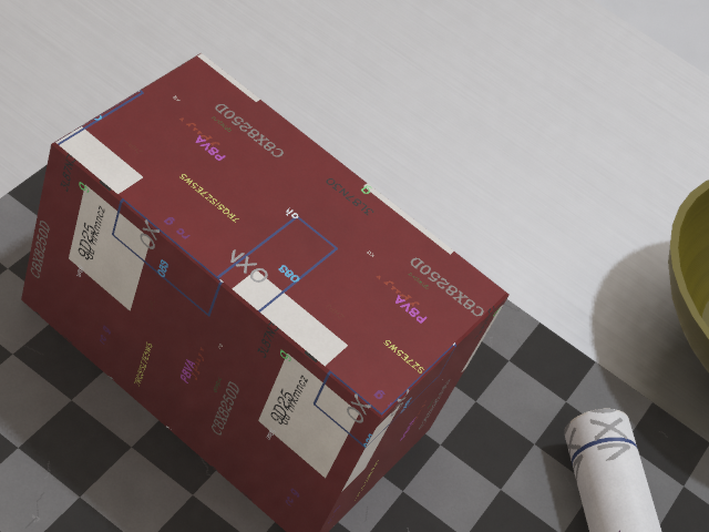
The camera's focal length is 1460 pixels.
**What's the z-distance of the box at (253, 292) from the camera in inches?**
Maybe 15.2in.

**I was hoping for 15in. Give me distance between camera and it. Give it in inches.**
Its depth is about 15.2in.

